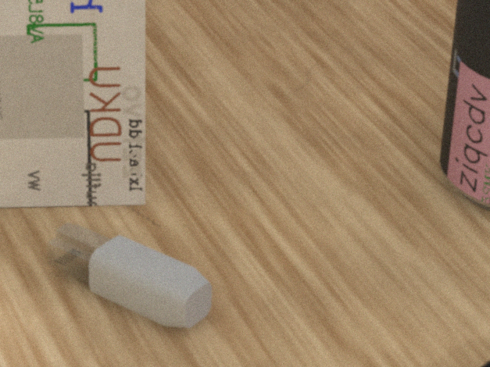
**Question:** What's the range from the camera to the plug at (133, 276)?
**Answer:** 41 cm

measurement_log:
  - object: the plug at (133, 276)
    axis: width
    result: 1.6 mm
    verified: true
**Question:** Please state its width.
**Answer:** That 1.6 mm doesn't fit this picture. I'd estimate 1.6 cm.

